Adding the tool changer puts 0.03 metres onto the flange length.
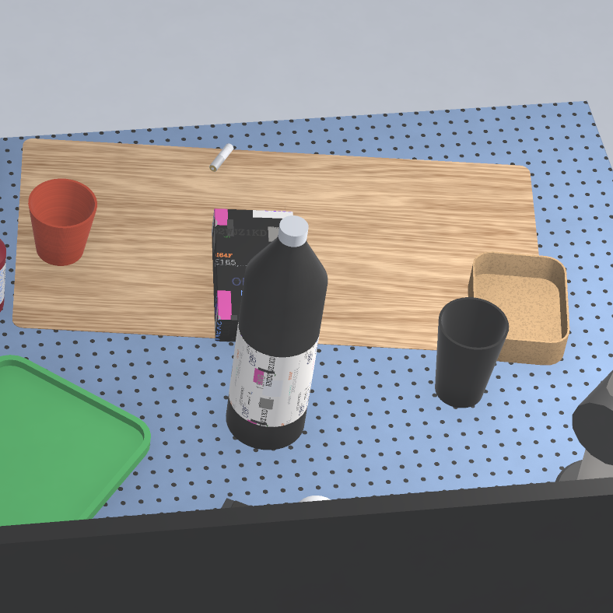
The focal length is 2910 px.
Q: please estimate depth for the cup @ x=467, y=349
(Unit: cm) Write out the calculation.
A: Actual size ≈ 6.7 cm
Edges: (437, 351), (498, 354)
Size in pixels = √((498 − 437)² + (354 − 351)²) = 61 px
Depth = focal length × actual size ÷ size in pixels = 2910 × 6.7 ÷ 61 = 319.6 cm
